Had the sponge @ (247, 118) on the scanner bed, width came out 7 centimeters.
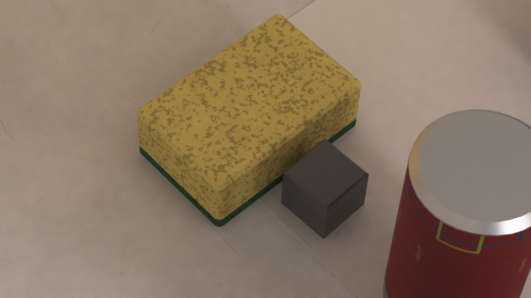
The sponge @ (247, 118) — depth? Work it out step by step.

Actual size ≈ 7.0 cm (as stated)
Endpoints: (207, 61), (288, 167)
Size in pixels = √((288 - 207)² + (167 - 61)²) = 133 px
Focal length ≈ 1380 px
Distance = focal length · actual size / size in pixels = 1380 · 7.0 / 133 = 72.6 cm
